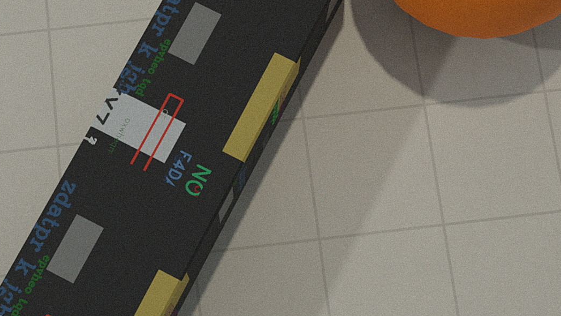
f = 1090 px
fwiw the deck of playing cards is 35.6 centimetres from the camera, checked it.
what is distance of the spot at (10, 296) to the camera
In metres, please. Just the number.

0.317

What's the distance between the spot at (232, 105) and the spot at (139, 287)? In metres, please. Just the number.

0.062

